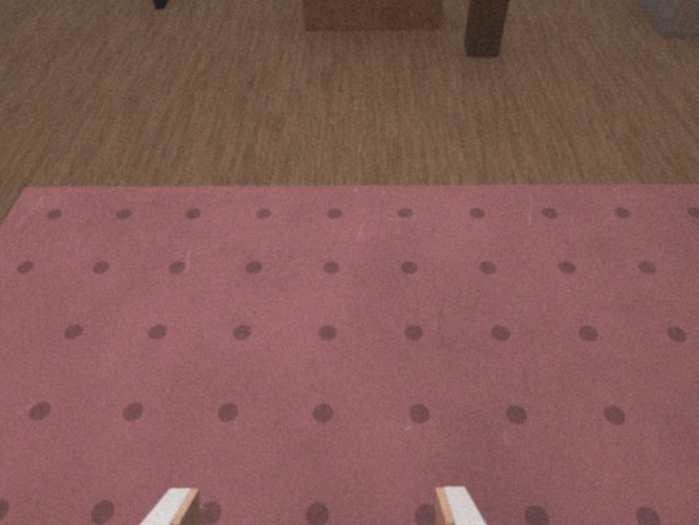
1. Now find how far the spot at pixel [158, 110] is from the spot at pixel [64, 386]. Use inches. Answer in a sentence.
It's about 75.8 inches.
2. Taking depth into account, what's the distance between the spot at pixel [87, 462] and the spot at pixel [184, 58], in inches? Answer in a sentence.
My estimate is 90.4 inches.
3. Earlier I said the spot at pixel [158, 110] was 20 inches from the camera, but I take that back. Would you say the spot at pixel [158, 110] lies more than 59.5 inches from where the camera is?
Yes
